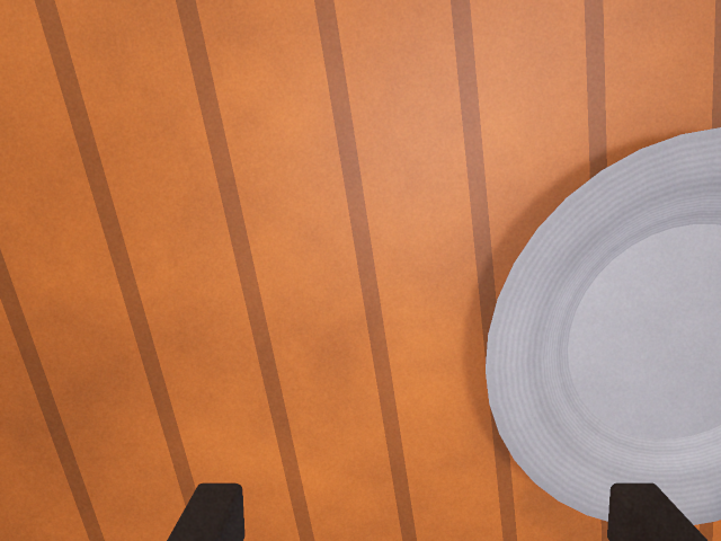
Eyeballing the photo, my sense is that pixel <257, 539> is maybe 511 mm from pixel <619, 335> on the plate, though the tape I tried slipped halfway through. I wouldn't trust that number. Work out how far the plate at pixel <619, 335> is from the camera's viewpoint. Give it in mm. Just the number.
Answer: 224
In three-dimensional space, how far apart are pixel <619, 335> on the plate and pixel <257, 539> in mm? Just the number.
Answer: 181
